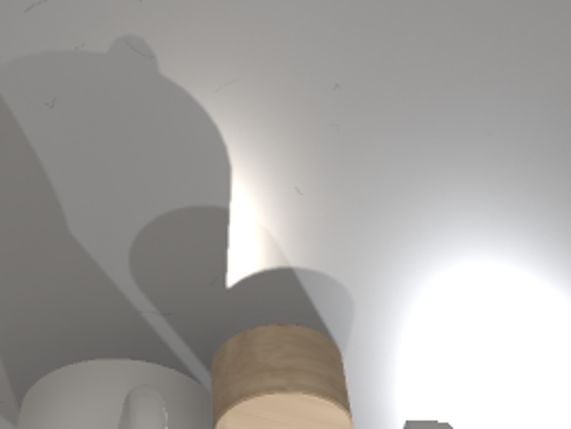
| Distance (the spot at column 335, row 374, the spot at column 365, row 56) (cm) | 10.1 |
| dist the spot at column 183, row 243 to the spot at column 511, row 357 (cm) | 11.7 |
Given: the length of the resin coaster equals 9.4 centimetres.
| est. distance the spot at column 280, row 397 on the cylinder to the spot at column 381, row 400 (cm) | 6.1 |
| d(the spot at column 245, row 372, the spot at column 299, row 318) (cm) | 2.4 |
